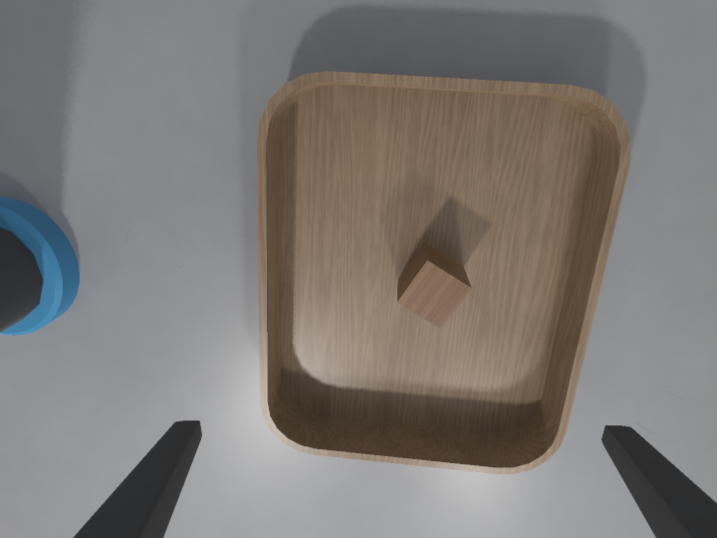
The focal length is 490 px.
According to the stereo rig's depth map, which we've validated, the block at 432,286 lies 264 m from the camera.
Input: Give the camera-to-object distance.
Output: I think there's been a mix-up: it looks like 264 mm, not 264 m.
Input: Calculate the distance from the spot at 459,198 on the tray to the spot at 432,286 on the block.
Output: Close to 57 mm.
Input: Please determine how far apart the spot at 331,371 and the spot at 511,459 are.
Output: Just about 127 mm.
